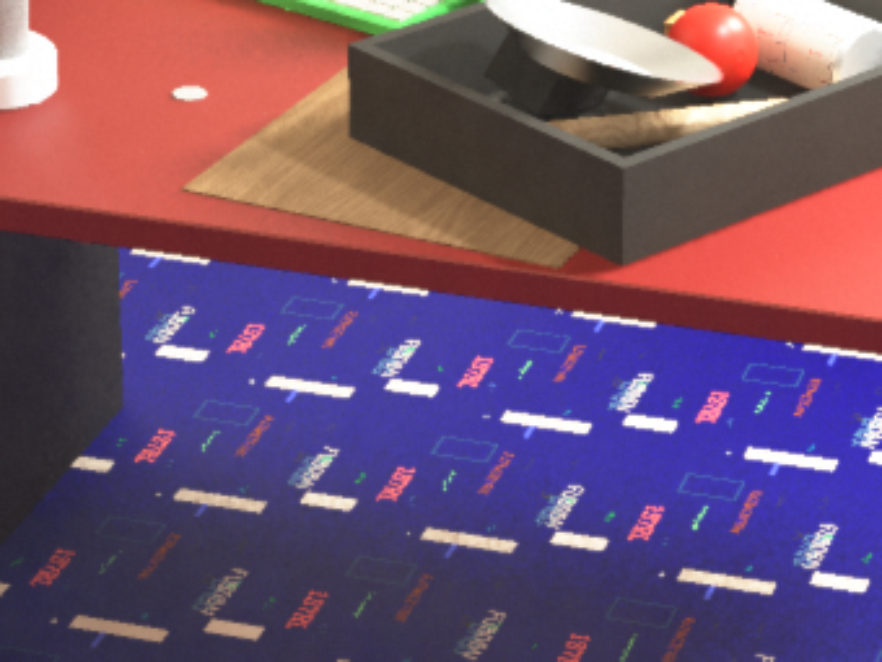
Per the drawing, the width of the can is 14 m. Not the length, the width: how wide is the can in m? Roughly 0.06 m. The 14 m figure must have the wrong number or unit.
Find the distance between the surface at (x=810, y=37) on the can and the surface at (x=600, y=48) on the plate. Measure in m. 0.17 m
